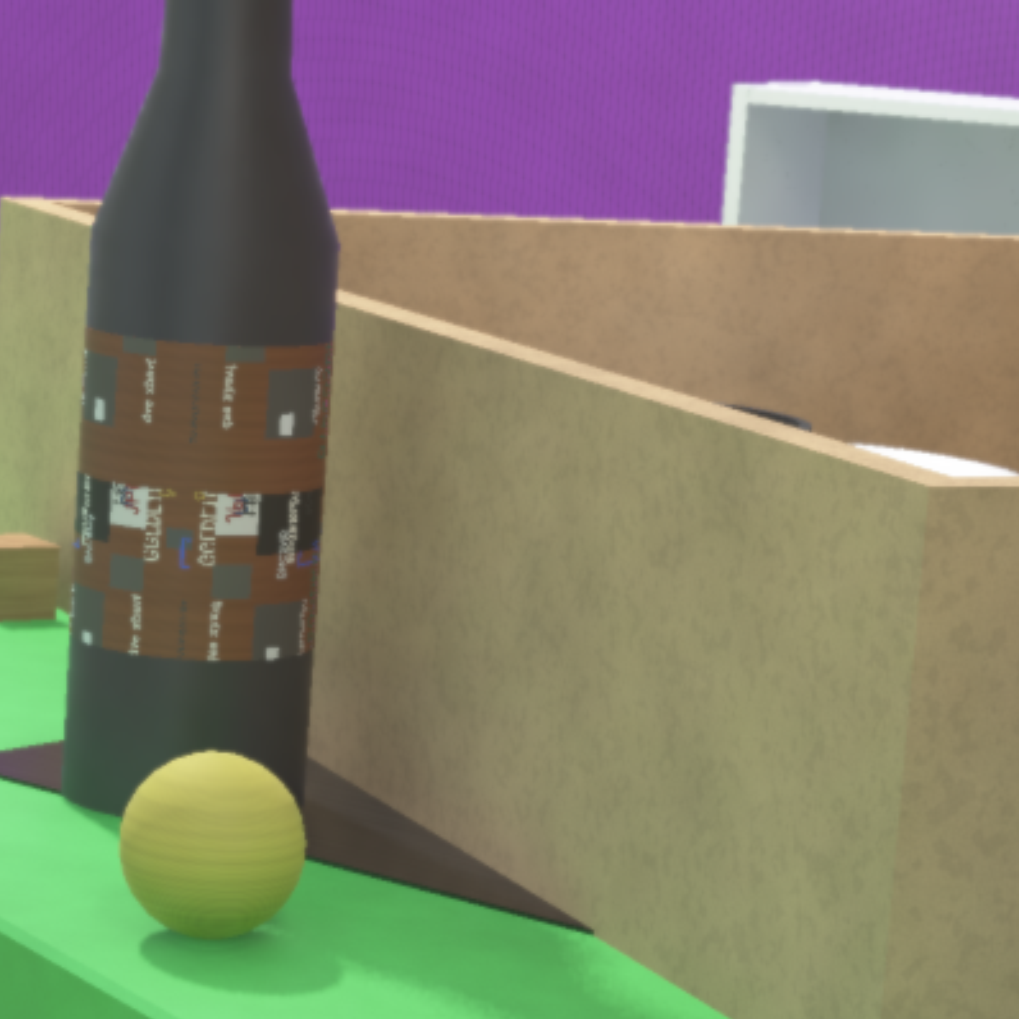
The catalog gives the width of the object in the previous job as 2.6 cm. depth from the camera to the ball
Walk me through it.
Physical size ≈ 3.8 cm
Edge pixels: (121, 846), (303, 846)
Size in pixels = 303 - 121 = 182 px
Focal length ≈ 3930 px
Depth = focal length × physical size / size in pixels = 3930 × 3.8 / 182 = 82.1 cm
